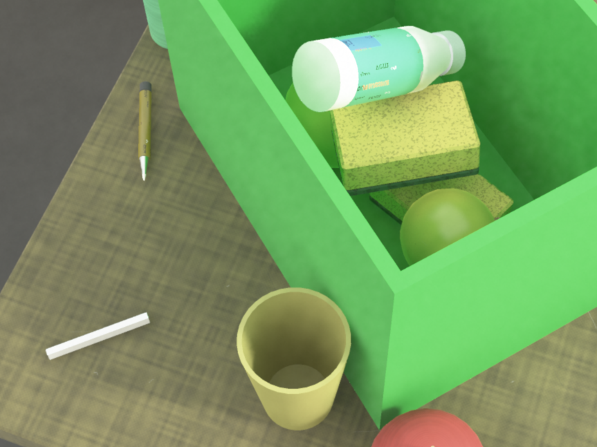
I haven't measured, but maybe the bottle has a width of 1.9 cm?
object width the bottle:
4.3 cm
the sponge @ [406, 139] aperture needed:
6.1 cm
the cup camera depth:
79.3 cm
